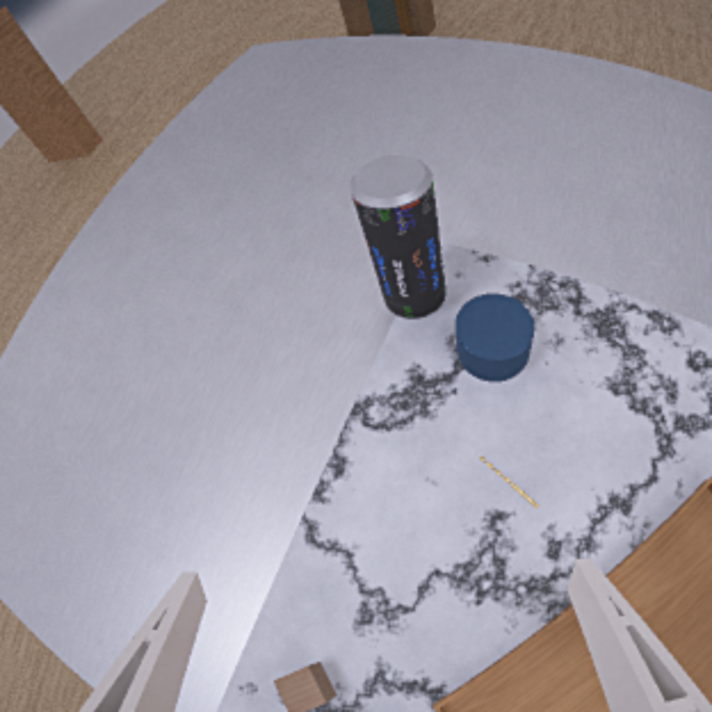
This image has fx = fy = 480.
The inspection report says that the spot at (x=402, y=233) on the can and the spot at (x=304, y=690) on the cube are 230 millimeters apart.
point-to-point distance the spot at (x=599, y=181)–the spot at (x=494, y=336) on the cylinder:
194 millimeters
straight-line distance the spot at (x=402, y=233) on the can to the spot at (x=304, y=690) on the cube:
230 millimeters
